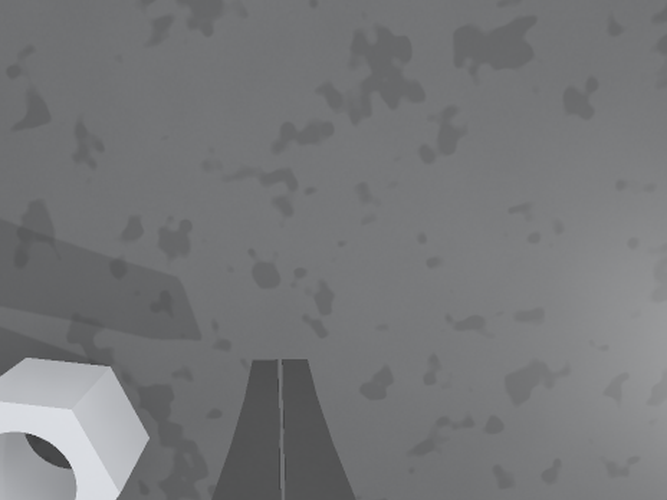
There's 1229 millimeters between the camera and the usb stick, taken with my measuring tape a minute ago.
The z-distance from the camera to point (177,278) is 105 millimeters.
